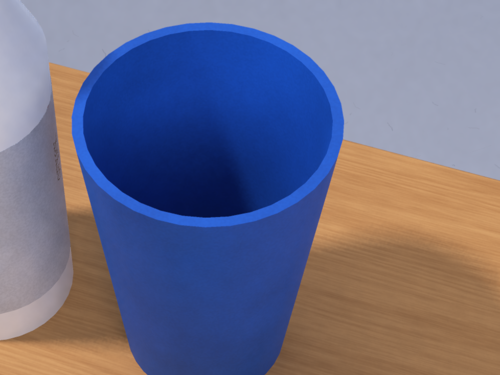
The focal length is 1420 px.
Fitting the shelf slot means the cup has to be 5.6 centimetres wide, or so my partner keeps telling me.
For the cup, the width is 6.8 centimetres.
